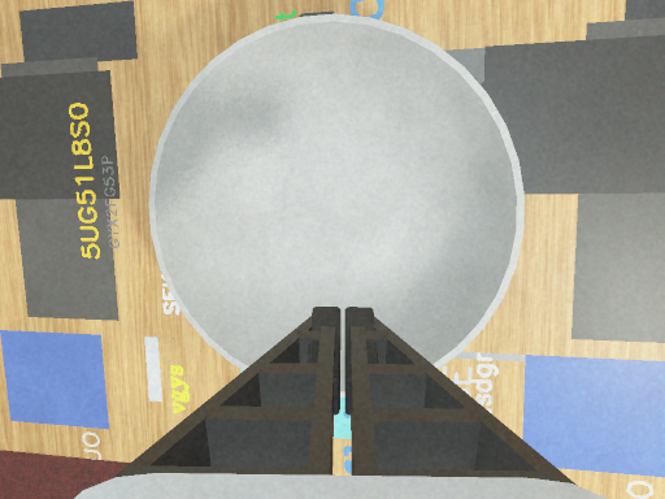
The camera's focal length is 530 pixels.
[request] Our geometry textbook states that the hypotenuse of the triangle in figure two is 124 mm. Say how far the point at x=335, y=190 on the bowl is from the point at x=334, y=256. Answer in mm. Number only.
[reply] 35
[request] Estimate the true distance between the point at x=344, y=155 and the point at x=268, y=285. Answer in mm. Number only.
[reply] 80
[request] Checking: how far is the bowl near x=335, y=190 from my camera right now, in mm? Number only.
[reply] 279
